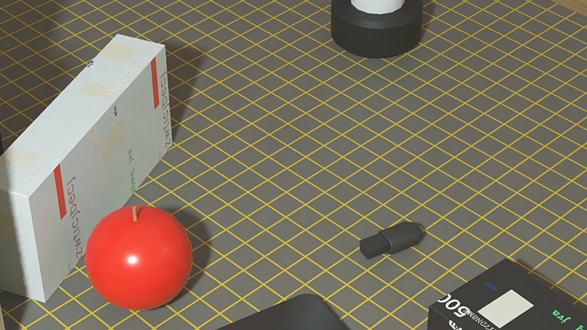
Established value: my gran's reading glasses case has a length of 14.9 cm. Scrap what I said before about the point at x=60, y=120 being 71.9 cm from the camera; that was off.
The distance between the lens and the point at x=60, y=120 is 89.1 cm.
